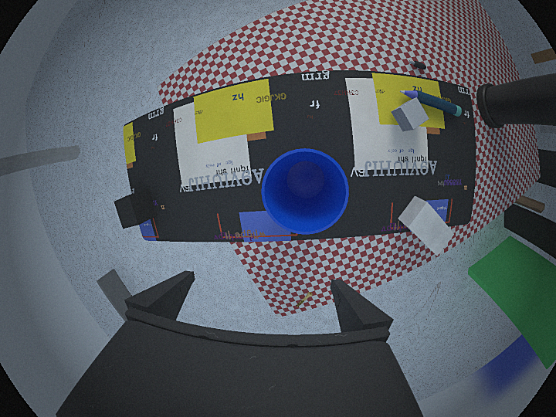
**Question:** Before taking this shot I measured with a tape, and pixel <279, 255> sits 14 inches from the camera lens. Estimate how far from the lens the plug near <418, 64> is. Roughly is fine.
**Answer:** Around 8 inches

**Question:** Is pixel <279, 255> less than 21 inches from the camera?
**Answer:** Yes

